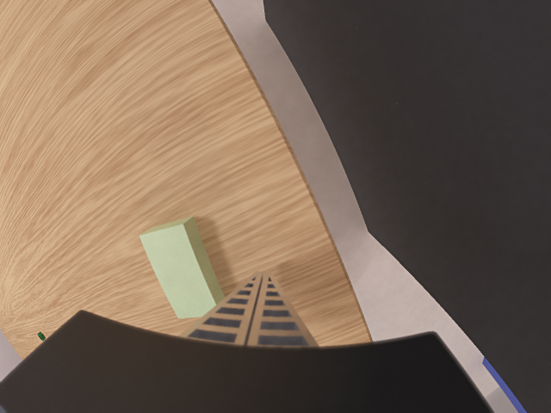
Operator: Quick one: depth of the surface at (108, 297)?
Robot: roughly 144mm
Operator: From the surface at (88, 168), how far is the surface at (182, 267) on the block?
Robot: roughly 98mm
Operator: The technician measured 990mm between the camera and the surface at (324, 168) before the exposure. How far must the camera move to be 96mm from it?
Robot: 894mm
